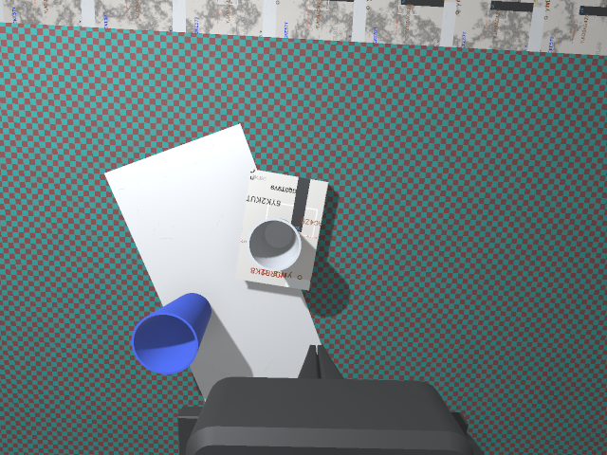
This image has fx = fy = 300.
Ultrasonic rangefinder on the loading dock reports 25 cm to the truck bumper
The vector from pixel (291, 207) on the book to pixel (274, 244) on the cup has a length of 6.2 cm.
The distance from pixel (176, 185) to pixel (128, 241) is 12.4 cm.
